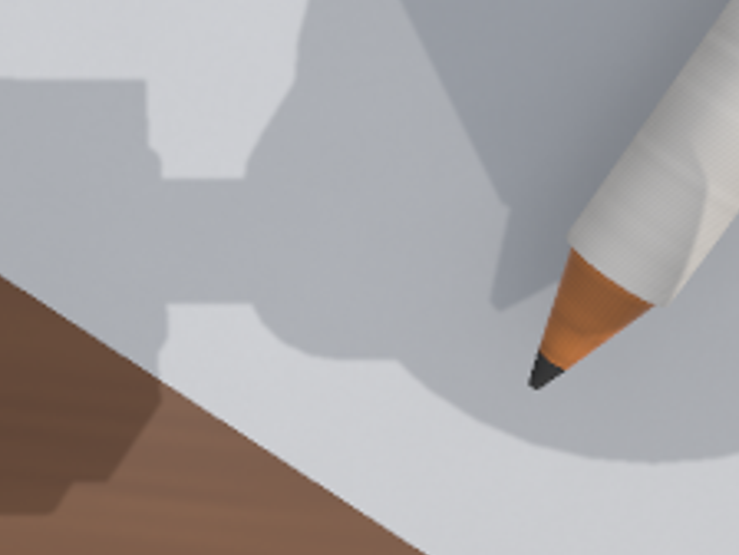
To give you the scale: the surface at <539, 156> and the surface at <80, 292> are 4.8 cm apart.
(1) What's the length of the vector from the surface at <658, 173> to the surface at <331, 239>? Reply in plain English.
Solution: I get 3.3 cm.
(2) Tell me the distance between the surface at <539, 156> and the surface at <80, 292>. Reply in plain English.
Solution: 4.8 cm, going by the figure you gave.
